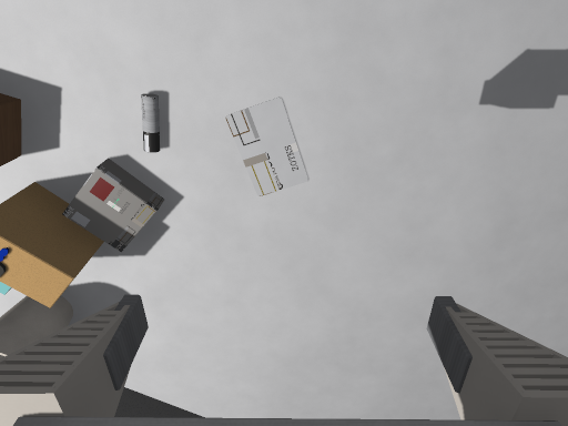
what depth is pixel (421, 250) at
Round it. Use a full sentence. Pixel (421, 250) sits 40 centimetres from the camera.
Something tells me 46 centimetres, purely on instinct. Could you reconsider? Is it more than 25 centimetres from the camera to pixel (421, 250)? Yep
